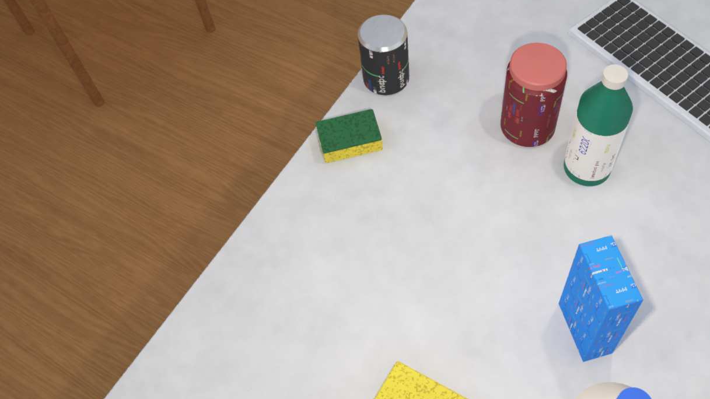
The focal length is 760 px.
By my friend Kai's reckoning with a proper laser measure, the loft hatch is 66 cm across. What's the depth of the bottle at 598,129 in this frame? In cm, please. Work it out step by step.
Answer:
Actual span: about 6.7 cm
Endpoints: (575, 117), (624, 133)
Span in the image = sqrt((624 - 575)^2 + (133 - 117)^2) = 52 px
Depth = focal length * actual span / span in the image = 760 * 6.7 / 52 = 97.9 cm
